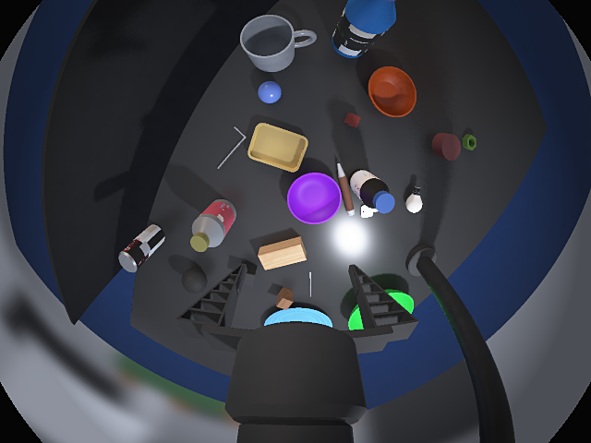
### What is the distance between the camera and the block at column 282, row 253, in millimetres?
Seen from the camera, the block at column 282, row 253 lies at a depth of 423 mm.

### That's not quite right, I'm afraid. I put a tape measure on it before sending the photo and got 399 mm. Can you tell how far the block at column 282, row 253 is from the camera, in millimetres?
The scene depth at the block at column 282, row 253 is 399 mm.

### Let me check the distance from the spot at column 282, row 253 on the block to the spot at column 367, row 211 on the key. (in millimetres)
The 3D distance between the spot at column 282, row 253 on the block and the spot at column 367, row 211 on the key comes to 184 mm.

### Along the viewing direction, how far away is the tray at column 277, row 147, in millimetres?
Seen from the camera, the tray at column 277, row 147 lies at a depth of 342 mm.

